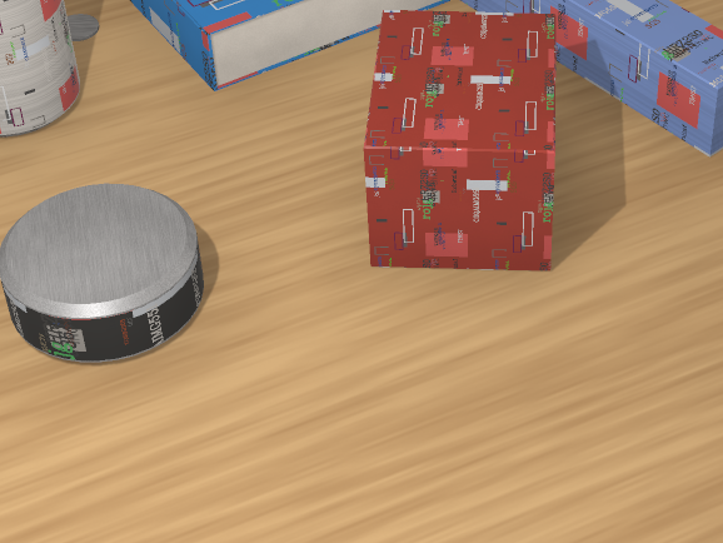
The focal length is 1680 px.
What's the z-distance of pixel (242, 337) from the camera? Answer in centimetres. around 74.2 cm
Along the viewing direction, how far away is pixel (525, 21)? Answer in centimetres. around 78.2 cm
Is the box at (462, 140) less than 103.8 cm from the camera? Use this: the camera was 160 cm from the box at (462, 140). nope
